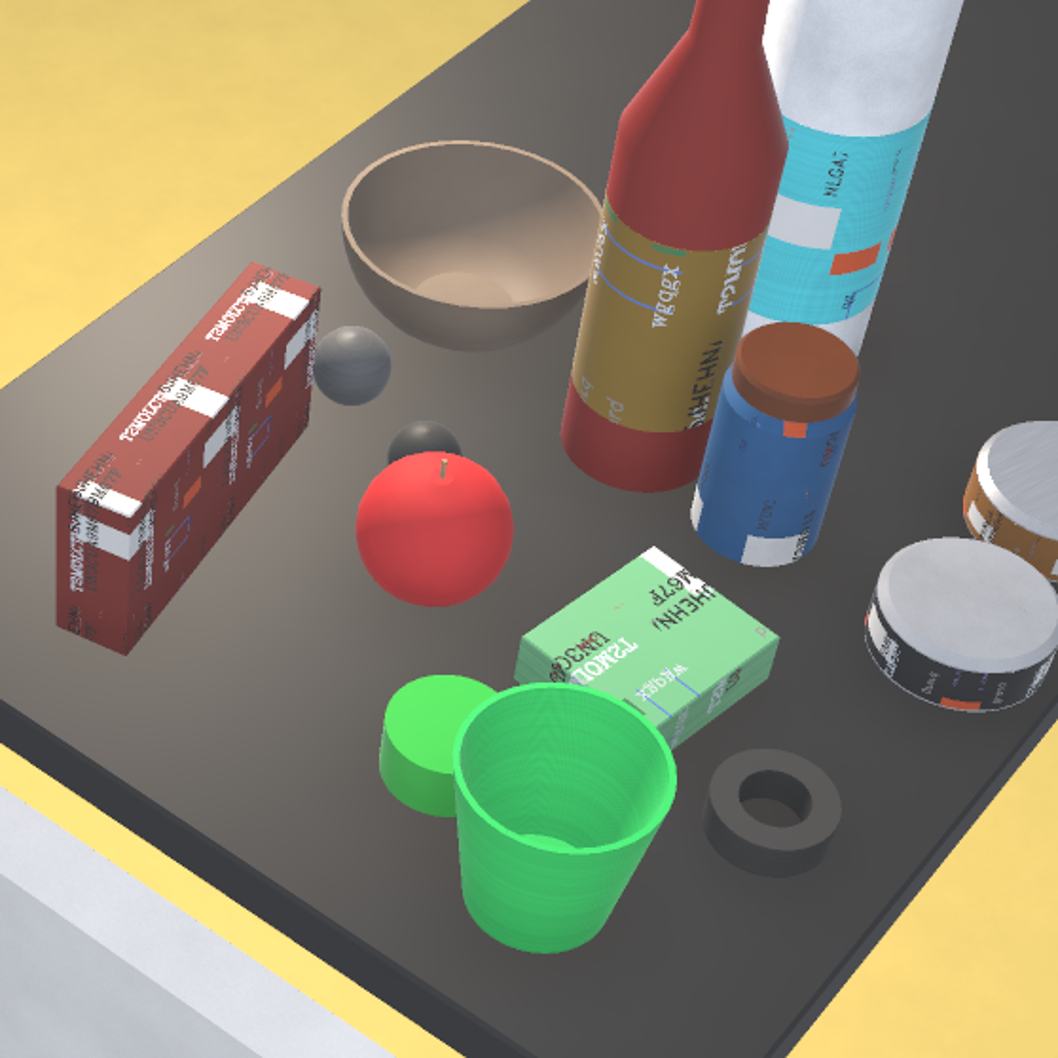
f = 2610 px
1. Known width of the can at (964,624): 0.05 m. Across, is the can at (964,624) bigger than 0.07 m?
no
